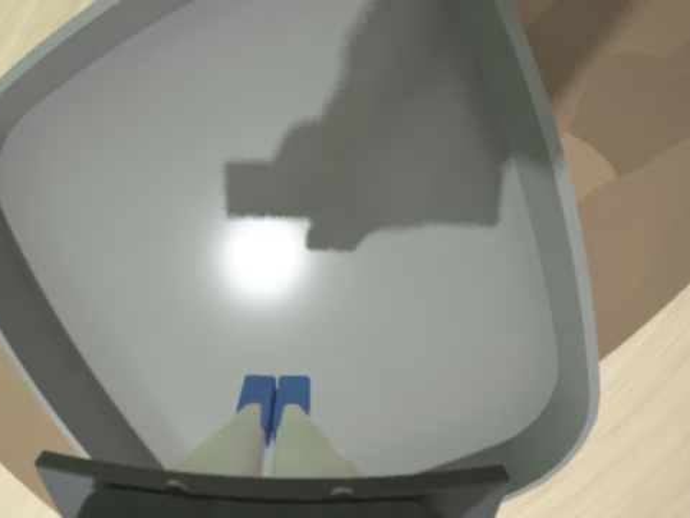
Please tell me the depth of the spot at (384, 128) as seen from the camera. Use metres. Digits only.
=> 0.175
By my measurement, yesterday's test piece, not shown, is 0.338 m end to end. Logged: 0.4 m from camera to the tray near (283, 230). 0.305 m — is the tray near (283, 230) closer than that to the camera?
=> no
